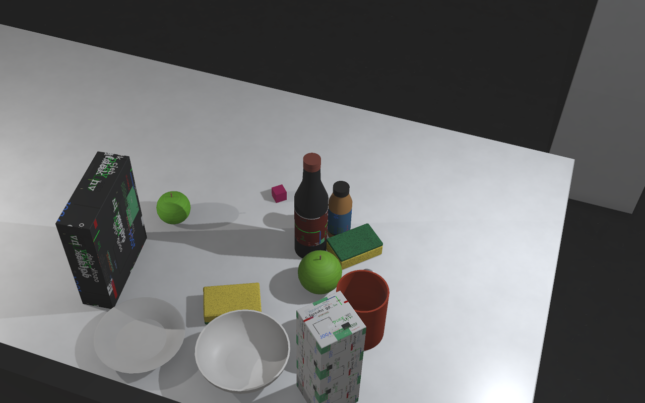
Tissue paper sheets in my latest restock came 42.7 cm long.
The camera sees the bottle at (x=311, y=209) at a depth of 134.3 cm.
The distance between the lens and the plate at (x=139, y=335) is 131.9 cm.
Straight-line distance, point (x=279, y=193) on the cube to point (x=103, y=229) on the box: 38.8 cm.
